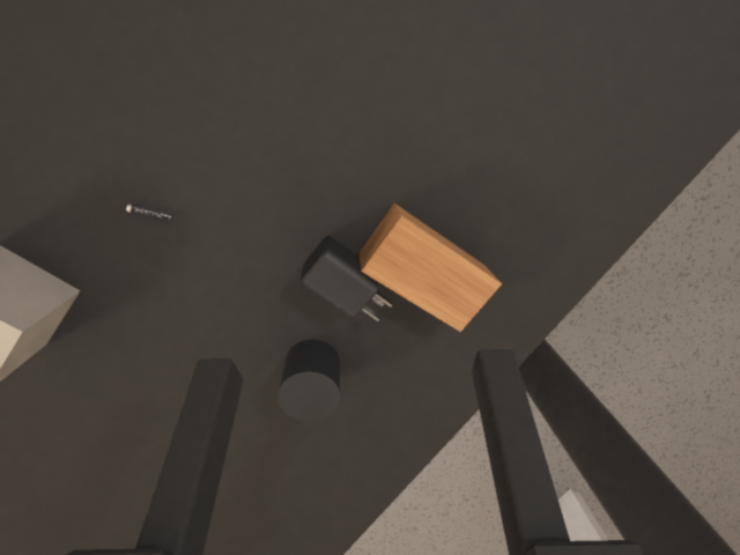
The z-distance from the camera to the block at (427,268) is 0.233 meters.
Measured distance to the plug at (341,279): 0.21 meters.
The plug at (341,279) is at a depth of 0.21 meters.
